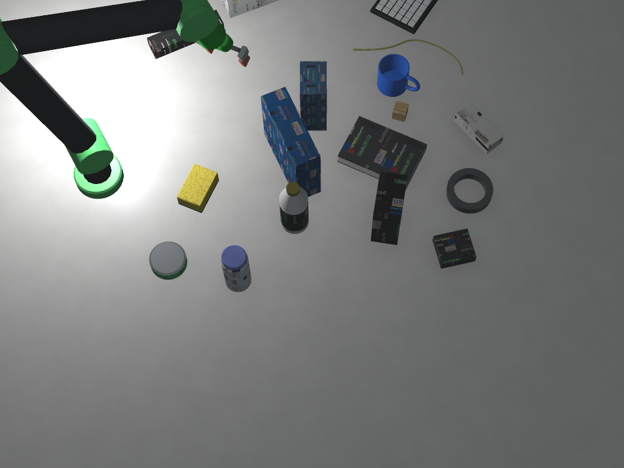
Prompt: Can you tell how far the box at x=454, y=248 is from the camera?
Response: ~2.62 m

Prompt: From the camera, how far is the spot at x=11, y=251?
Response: ~2.66 m

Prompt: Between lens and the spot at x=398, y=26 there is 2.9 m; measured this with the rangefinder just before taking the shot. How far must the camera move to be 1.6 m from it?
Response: 1.3 m

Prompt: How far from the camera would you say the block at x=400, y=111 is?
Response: ~2.77 m

